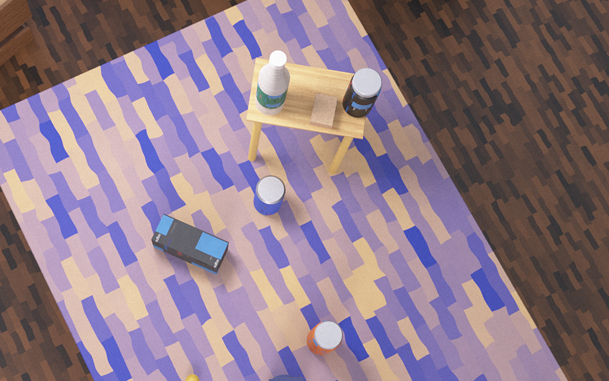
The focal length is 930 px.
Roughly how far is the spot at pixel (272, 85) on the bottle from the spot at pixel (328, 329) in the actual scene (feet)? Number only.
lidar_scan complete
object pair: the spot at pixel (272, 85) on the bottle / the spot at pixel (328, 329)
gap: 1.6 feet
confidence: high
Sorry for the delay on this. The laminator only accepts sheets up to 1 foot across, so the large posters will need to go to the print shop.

1.6

